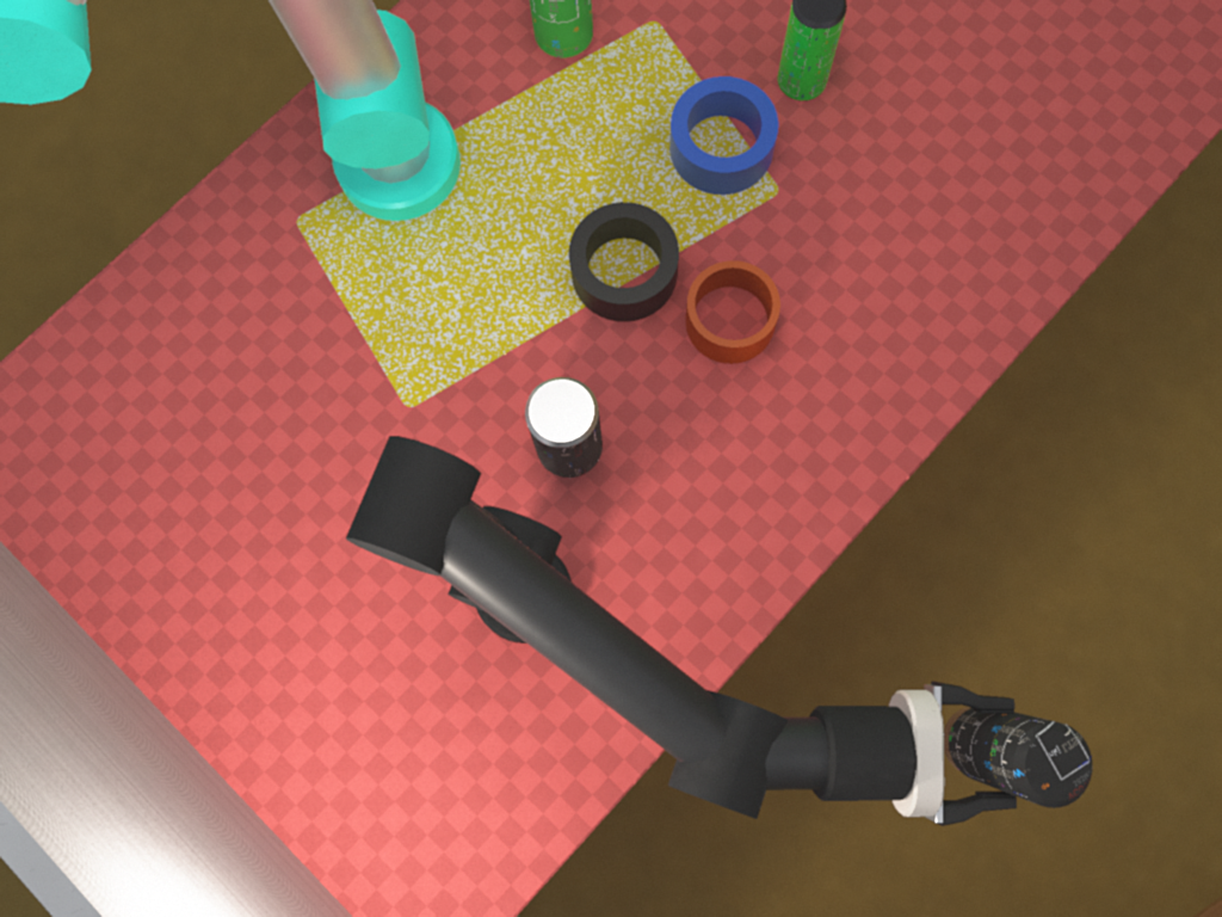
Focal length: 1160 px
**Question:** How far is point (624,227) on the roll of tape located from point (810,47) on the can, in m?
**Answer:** approx 0.254 m

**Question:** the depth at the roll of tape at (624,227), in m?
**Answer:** Around 1.185 m.

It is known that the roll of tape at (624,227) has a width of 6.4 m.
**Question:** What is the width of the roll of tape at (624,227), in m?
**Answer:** That 6.4 m doesn't fit this picture. I'd estimate 0.108 m.

